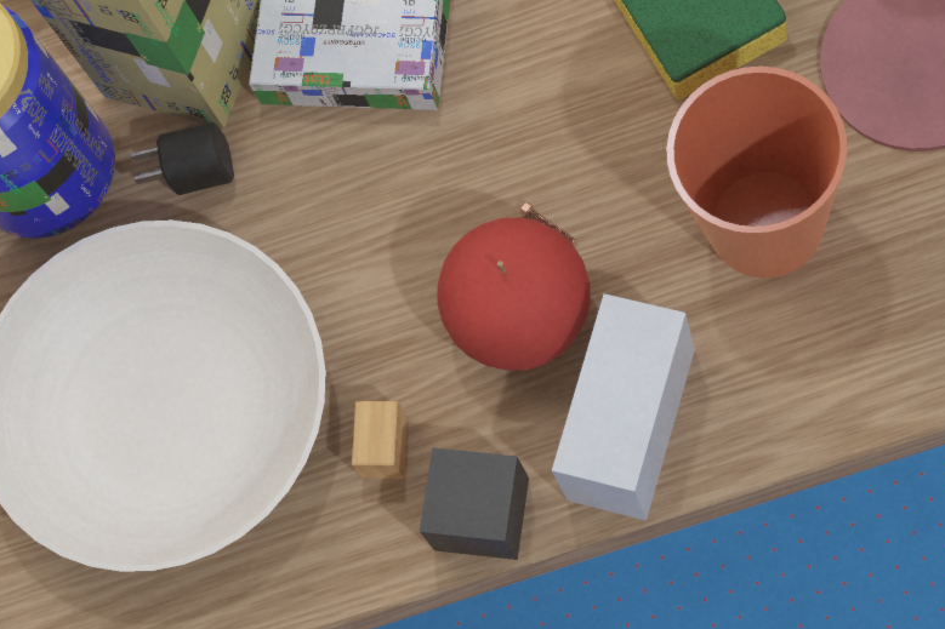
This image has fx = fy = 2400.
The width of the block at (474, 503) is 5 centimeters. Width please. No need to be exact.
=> The block at (474, 503) has a width of 5 centimeters.
